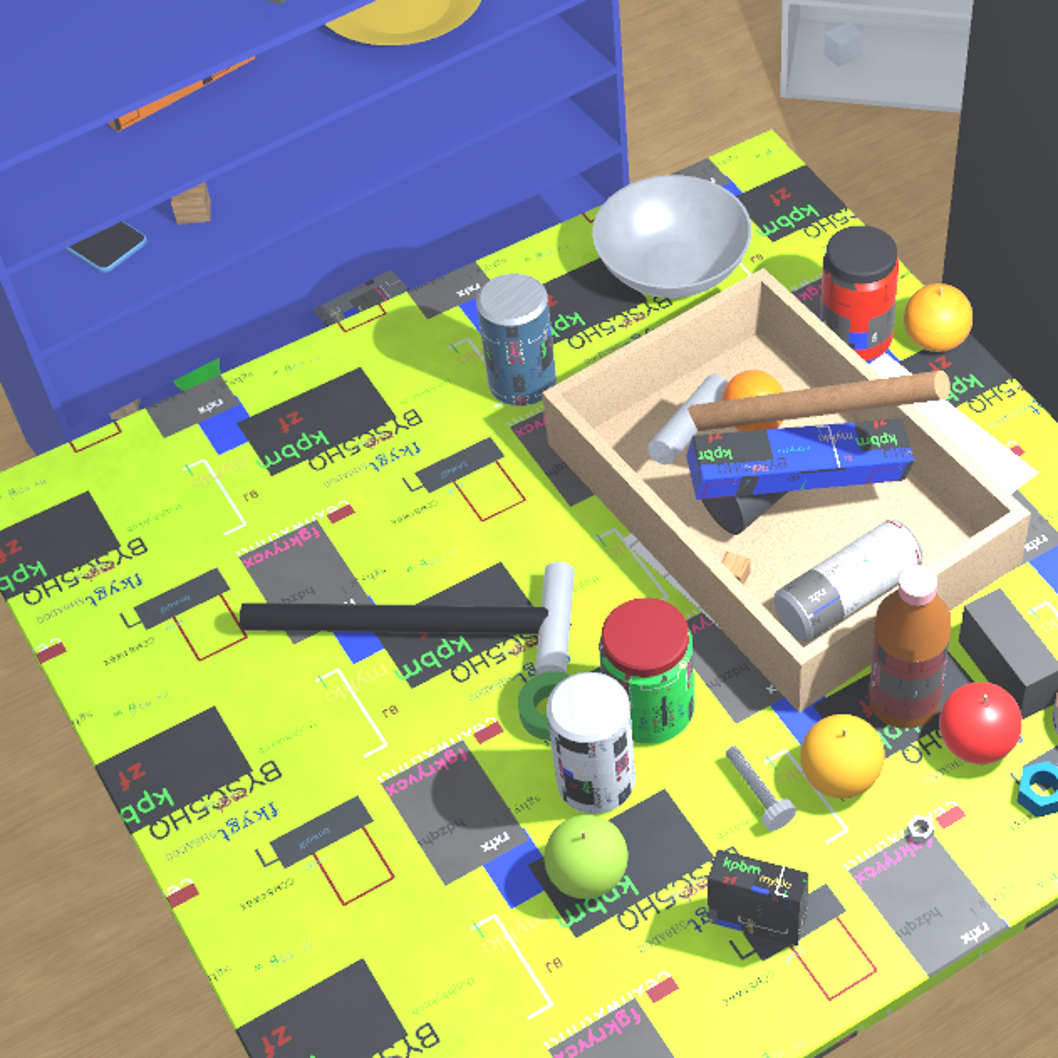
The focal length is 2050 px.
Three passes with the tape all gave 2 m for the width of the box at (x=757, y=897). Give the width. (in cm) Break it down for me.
2 m can't be right, so I'll go by the picture.
Depth ≈ 158.9 cm
Opposite edges: (707, 884), (805, 909)
Apparent span = √((805 - 707)² + (909 - 884)²) = 101 px
True span = depth × apparent span / focal length = 158.9 × 101 / 2050 = 7.8 cm
